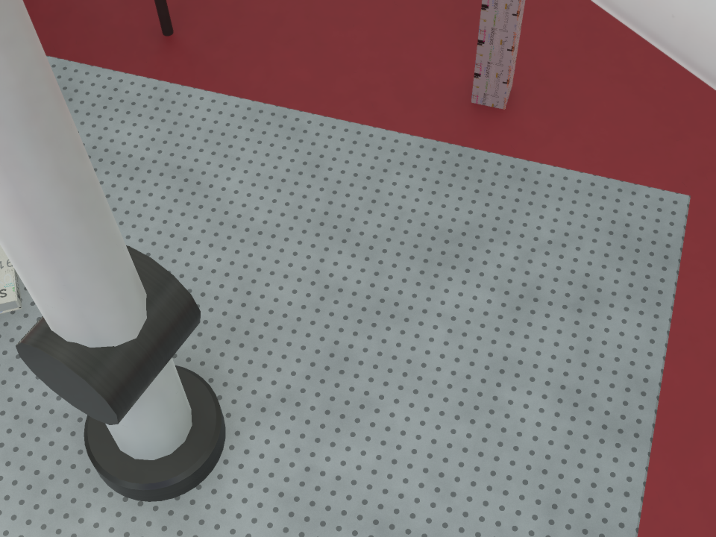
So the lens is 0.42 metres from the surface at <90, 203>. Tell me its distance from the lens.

0.42 metres.

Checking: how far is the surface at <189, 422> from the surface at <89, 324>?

Approximately 0.157 metres.

